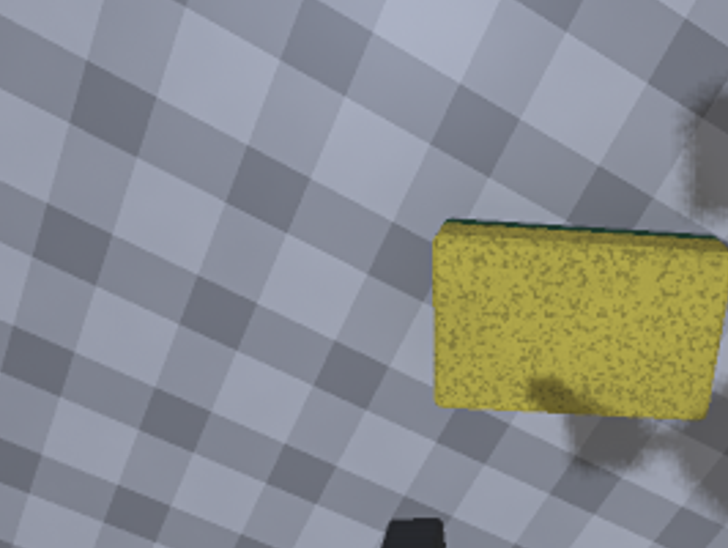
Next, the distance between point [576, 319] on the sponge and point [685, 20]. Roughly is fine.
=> 10cm
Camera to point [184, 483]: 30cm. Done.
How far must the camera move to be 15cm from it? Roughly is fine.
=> 15cm
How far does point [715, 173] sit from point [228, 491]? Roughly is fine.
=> 24cm
